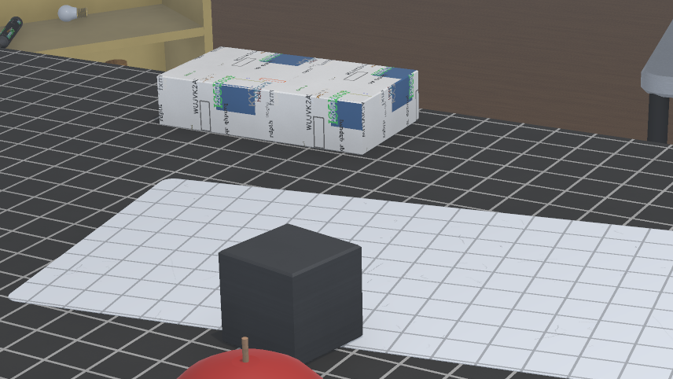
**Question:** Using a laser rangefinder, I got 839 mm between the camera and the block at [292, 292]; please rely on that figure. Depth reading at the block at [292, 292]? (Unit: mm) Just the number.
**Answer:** 839

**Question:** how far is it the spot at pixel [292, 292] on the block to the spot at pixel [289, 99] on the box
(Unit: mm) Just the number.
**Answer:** 354

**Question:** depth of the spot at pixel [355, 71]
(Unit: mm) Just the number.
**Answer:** 1219

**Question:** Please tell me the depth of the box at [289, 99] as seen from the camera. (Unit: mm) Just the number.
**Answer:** 1175

